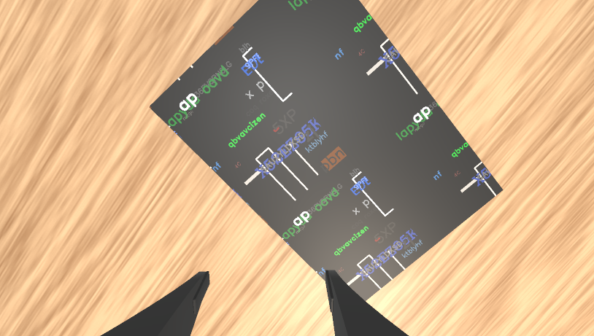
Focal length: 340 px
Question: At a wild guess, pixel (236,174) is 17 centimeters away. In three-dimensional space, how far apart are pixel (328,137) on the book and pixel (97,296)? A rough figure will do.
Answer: ~19 centimeters

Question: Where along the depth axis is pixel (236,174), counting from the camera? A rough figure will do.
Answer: ~21 centimeters

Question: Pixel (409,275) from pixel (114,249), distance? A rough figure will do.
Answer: ~20 centimeters

